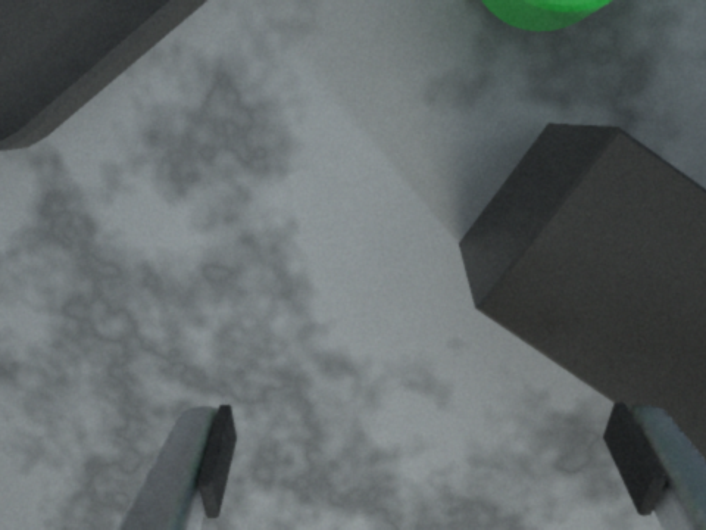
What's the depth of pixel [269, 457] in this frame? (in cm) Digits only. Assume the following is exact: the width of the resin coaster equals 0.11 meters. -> 20.6
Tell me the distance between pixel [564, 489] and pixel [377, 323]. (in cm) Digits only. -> 8.8
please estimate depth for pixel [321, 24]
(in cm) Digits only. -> 16.6
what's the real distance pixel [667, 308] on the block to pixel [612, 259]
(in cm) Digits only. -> 1.5
